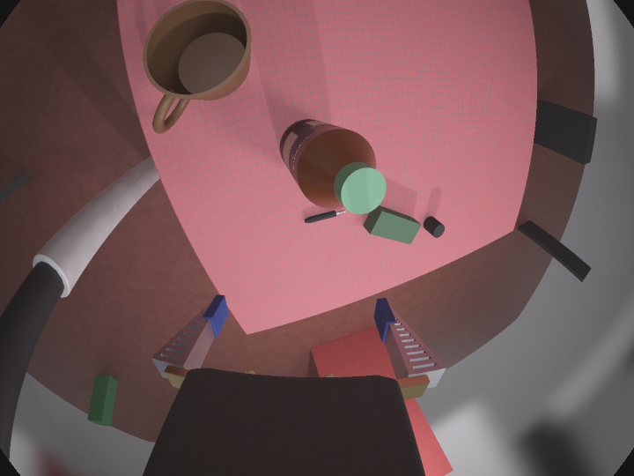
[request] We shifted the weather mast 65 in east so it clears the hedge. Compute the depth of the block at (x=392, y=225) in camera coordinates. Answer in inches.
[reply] Seen from the camera, the block at (x=392, y=225) lies at a depth of 12.5 in.
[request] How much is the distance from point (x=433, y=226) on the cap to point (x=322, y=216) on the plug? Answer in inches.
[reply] A string stretched from point (x=433, y=226) on the cap to point (x=322, y=216) on the plug would measure 7.3 in.
